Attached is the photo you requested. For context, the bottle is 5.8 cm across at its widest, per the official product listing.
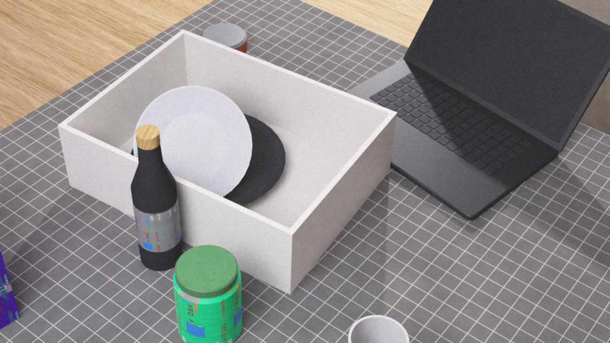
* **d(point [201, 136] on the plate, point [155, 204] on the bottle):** 20.7 cm
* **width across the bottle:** 5.8 cm
